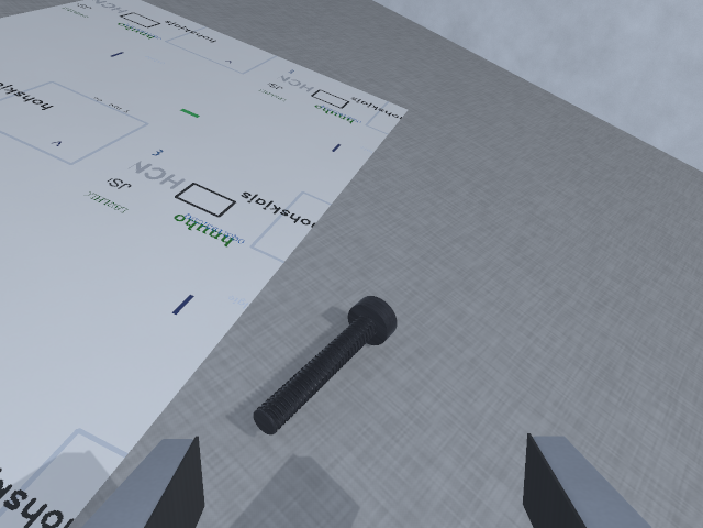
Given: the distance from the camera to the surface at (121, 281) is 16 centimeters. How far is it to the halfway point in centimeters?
8
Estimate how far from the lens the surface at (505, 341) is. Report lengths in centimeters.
18.4
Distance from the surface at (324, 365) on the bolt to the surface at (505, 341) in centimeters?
7.6
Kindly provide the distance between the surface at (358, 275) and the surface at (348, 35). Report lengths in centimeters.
26.8
